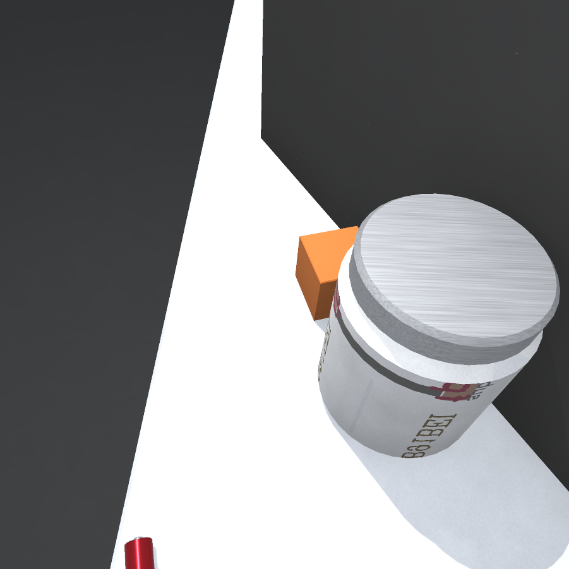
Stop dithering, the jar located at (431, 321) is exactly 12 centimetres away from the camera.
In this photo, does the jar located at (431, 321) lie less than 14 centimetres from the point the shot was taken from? Yes
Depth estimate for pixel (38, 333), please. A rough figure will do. About 98 centimetres
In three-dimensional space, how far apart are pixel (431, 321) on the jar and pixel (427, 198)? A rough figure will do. About 5 centimetres
